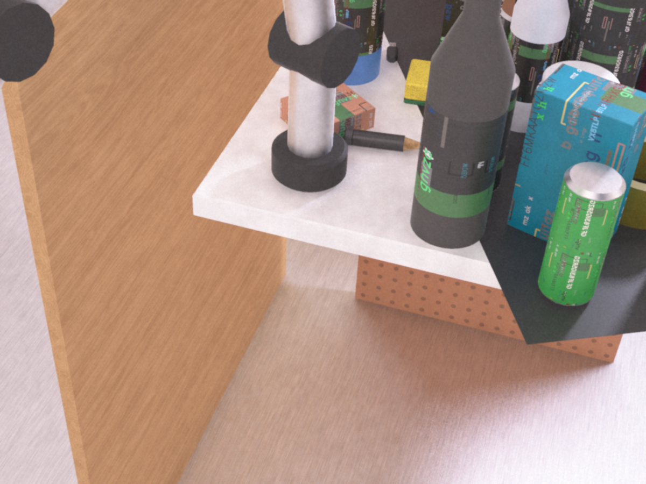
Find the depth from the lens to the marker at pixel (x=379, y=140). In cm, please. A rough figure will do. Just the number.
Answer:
111
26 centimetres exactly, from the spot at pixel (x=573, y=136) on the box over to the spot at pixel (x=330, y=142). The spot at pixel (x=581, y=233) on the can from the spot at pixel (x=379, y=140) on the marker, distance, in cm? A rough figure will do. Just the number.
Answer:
31
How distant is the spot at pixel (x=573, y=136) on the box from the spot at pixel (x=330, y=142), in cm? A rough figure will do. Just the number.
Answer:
26
